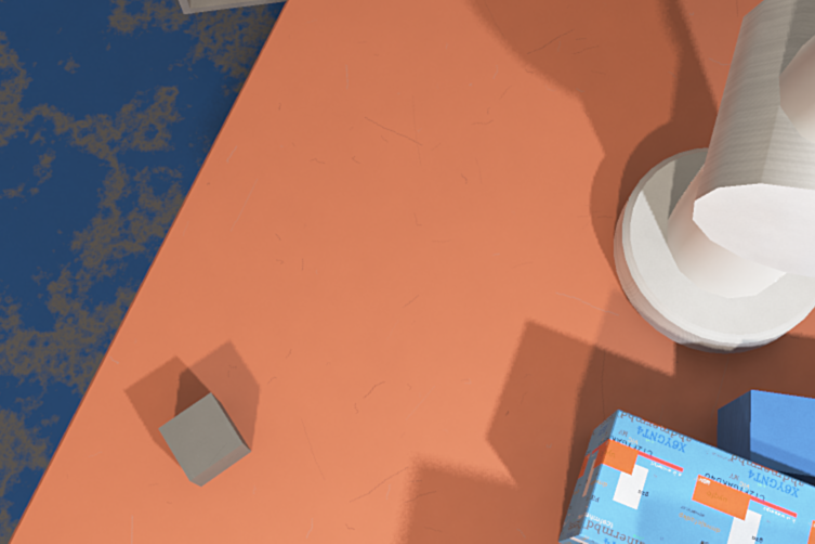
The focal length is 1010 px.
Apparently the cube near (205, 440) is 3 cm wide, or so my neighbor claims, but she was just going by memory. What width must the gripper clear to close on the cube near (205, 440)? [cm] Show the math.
Depth ≈ 55.5 cm
Endpoints: (176, 459), (232, 422)
Size in pixels = √((232 − 176)² + (459 − 422)²) = 67 px
Real size = depth × size in pixels ÷ focal length = 55.5 × 67 ÷ 1010 = 3.7 cm
